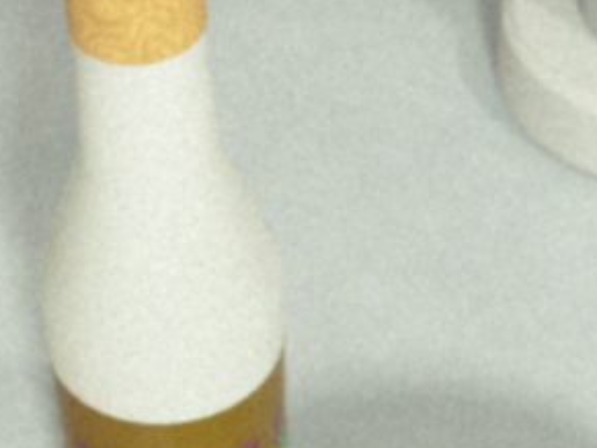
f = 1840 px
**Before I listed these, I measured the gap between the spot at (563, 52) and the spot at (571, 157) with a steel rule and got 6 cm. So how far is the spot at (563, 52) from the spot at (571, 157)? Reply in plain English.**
Straight line: 6 cm.

